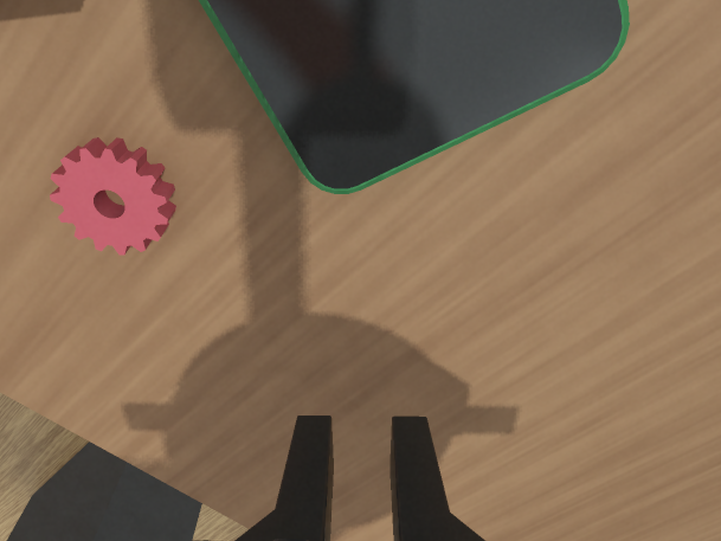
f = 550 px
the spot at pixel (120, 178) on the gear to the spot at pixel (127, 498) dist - 99 centimetres
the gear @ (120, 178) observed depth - 12 centimetres
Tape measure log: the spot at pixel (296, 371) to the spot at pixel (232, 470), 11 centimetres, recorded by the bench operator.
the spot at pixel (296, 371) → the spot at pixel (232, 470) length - 11 centimetres
